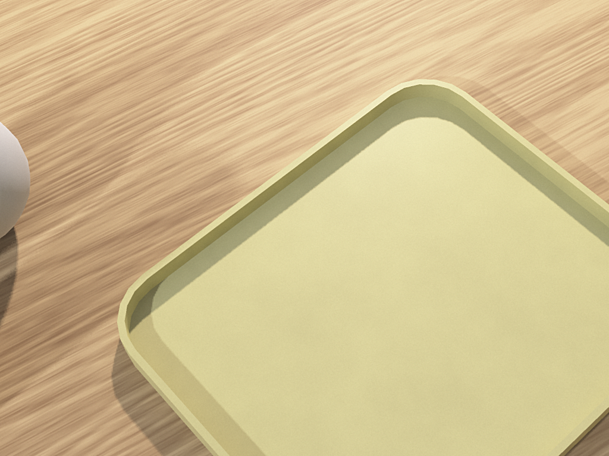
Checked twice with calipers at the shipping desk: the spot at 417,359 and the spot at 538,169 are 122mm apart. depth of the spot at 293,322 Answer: 489mm.
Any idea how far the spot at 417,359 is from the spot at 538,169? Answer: 122mm.
